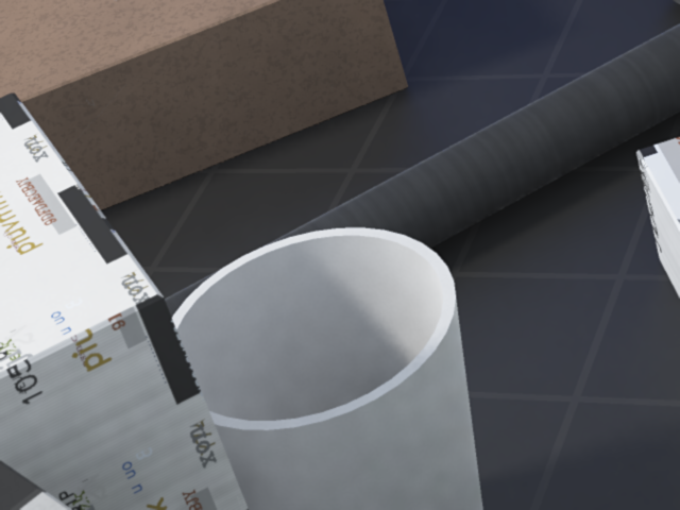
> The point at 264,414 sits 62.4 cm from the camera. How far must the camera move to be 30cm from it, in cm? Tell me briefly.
That would be 32.4cm.
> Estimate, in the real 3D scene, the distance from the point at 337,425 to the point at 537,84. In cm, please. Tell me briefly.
It comes to 31.2cm.
